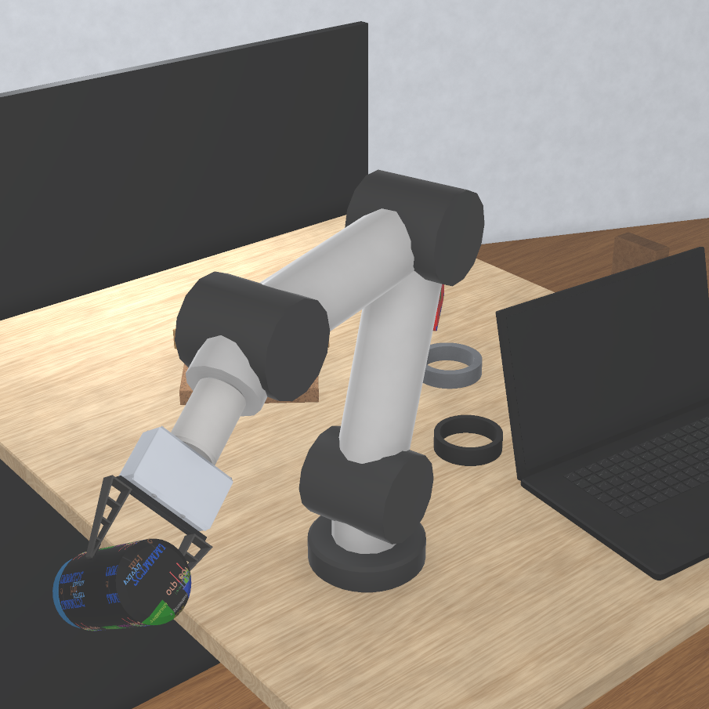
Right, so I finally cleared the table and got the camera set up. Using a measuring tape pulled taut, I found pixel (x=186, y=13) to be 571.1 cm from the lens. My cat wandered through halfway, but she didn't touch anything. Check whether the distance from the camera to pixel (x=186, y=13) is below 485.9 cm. no
